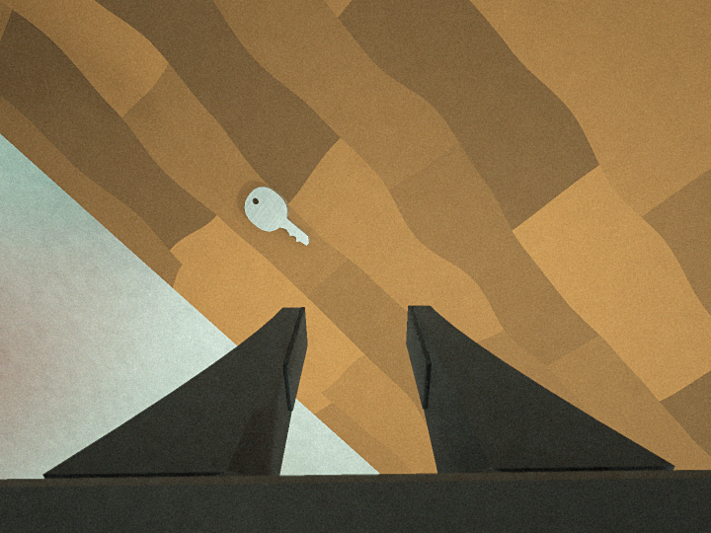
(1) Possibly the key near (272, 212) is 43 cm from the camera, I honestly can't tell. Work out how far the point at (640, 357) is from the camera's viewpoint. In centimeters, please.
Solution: 20
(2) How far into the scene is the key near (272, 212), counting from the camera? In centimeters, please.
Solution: 20
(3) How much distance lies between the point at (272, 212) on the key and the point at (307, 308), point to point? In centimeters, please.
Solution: 7
